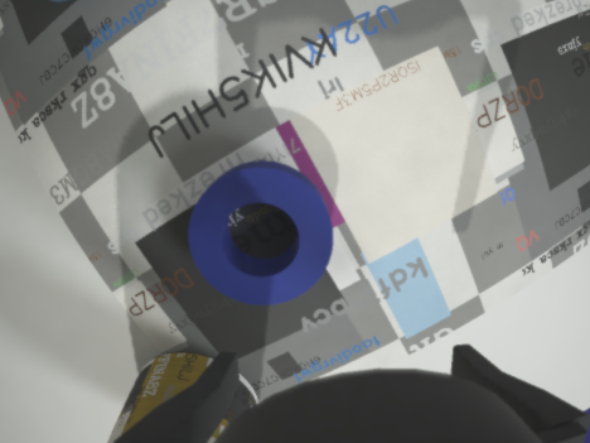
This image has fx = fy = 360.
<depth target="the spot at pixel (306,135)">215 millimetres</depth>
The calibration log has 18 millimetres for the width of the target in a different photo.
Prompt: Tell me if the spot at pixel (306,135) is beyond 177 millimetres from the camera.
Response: Yes.

